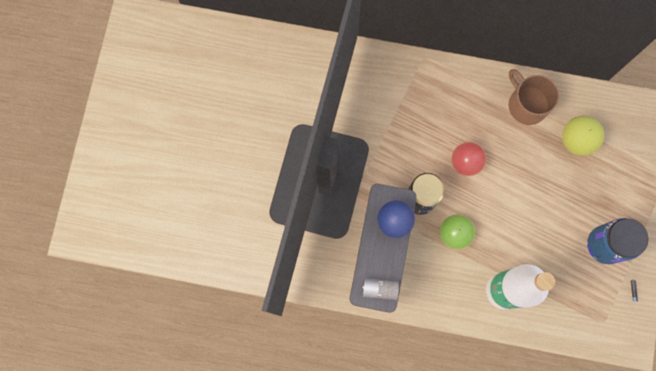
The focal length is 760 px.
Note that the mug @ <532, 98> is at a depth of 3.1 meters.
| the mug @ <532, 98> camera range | 3.1 meters |
